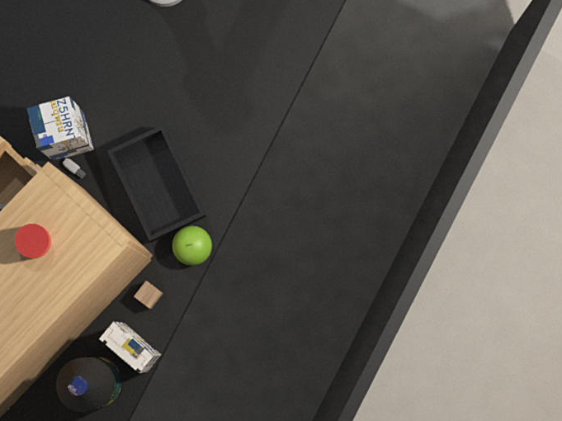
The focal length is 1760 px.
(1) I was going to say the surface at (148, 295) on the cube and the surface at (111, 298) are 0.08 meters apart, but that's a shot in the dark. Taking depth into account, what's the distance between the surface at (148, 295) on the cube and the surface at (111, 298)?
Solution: Looks like 0.06 meters.
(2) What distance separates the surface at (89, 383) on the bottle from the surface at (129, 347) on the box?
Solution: Estimated: 0.13 meters.
